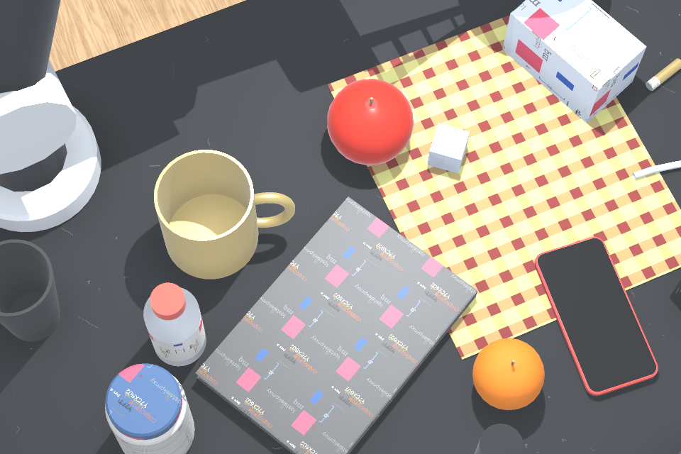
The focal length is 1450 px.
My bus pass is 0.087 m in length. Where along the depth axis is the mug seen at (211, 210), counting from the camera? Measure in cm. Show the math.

True size ≈ 12.0 cm
Opposite edges: (167, 166), (254, 252)
Apparent size = √((254 − 167)² + (252 − 166)²) = 122 px
Depth = focal length × true size ÷ apparent size = 1450 × 12.0 ÷ 122 = 142.6 cm
